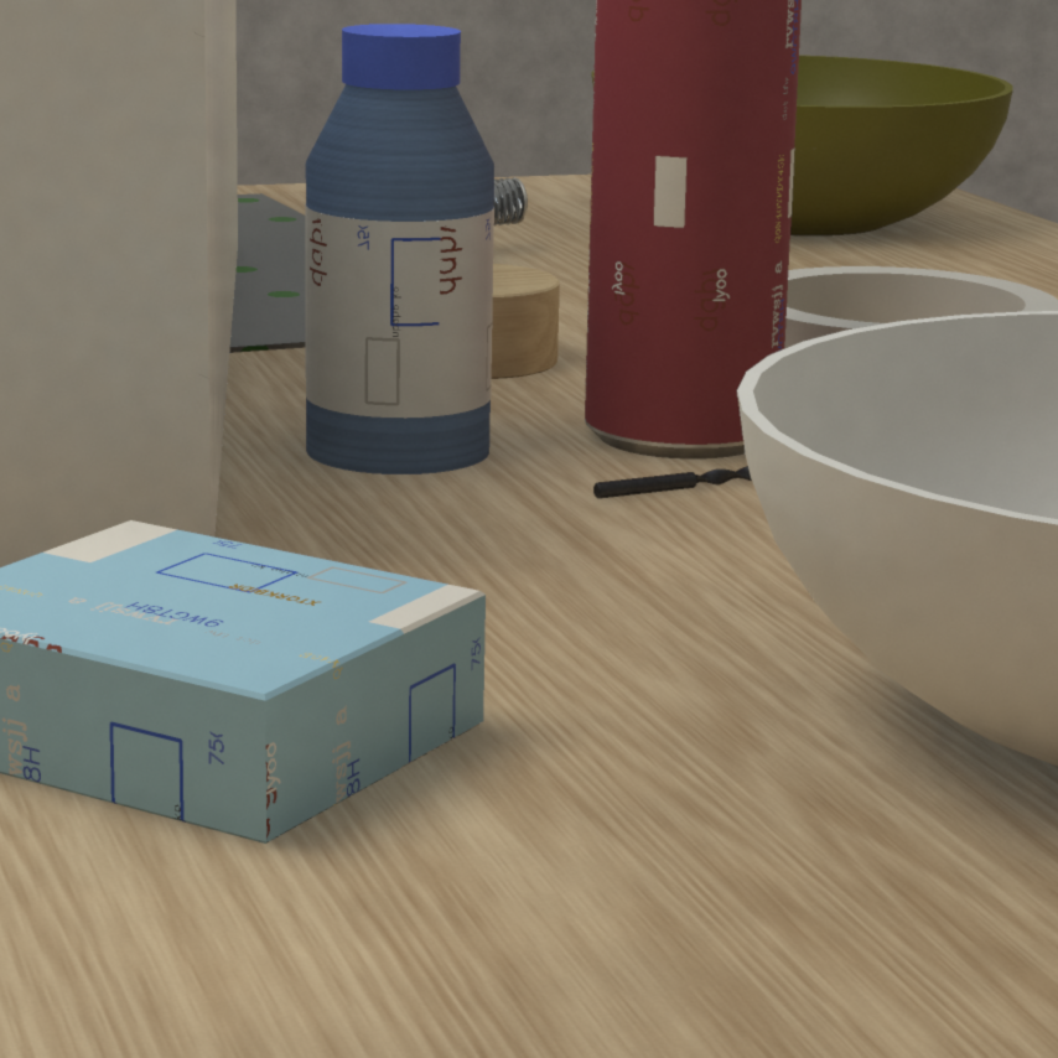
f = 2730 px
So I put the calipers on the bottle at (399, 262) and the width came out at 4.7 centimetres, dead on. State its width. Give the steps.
True size = 4.7 cm (as stated)
So the width is 4.7 cm.
